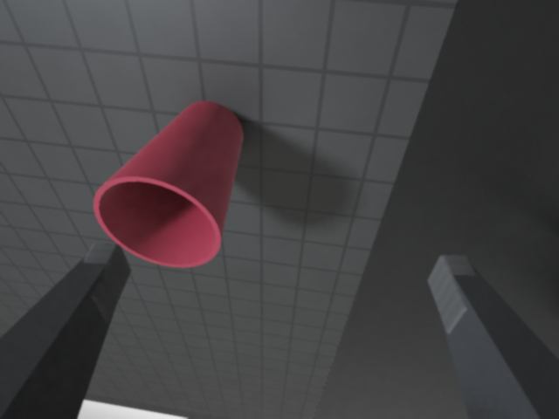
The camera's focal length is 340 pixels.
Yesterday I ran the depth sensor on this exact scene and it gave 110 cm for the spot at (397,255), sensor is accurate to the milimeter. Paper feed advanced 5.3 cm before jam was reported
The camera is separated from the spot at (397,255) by 110 cm.
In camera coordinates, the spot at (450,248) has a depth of 104 cm.
